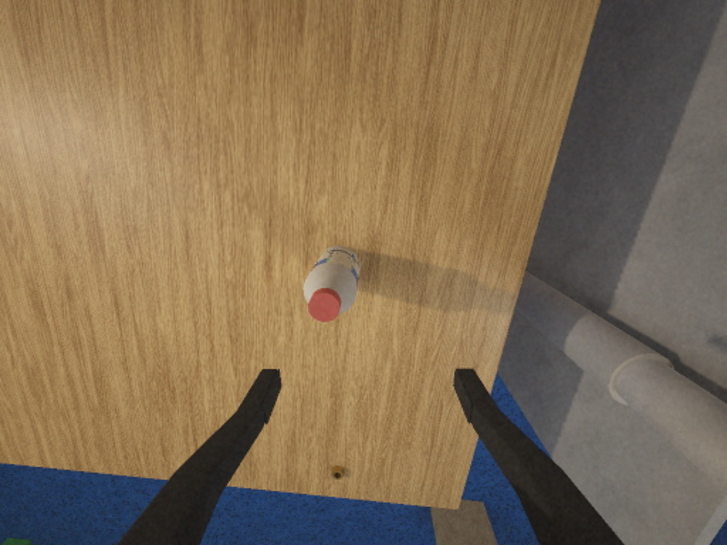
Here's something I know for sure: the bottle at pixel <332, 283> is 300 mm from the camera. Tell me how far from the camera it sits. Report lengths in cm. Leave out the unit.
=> 30
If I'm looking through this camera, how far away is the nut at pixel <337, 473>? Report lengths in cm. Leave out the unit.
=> 52.9
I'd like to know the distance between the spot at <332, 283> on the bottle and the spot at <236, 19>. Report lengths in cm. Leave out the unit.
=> 31
